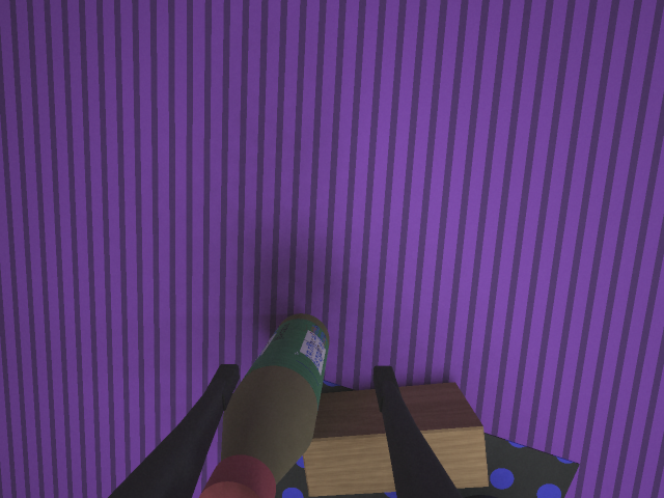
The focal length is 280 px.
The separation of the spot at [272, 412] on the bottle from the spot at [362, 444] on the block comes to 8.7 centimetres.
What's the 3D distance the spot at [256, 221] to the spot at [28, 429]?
26.8 centimetres
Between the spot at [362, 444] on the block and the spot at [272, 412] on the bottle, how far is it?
8.7 centimetres
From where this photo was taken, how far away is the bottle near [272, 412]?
11.3 centimetres
